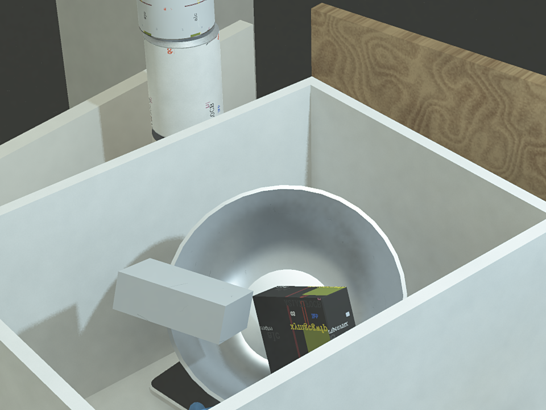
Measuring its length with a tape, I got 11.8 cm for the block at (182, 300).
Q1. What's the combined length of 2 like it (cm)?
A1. 23.6 cm

